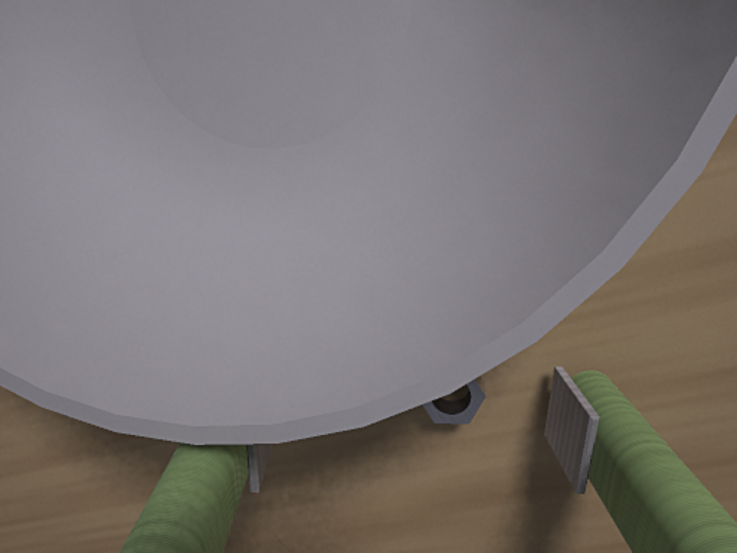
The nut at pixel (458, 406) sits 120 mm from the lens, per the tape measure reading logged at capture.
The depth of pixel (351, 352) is 88 mm.
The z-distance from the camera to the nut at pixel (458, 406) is 120 mm.
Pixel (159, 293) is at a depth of 107 mm.
